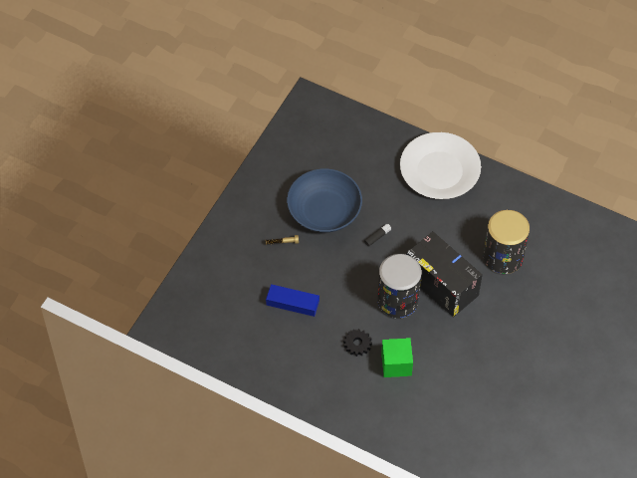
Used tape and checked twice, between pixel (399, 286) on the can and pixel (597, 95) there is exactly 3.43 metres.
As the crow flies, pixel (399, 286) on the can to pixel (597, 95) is 3.43 metres.
